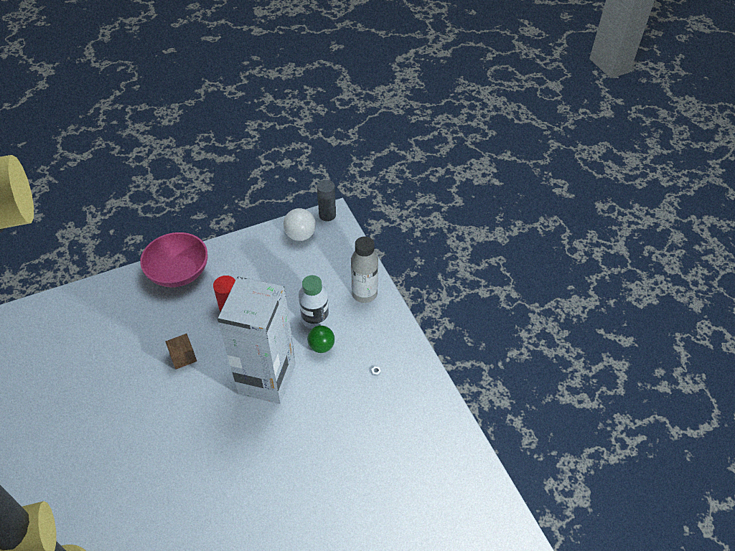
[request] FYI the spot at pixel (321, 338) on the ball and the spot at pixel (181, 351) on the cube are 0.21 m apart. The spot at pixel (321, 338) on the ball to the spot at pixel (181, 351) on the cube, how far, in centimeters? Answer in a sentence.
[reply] The answer is 21 cm.
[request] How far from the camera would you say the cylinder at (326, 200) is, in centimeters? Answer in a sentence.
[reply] It's 124.2 cm away.
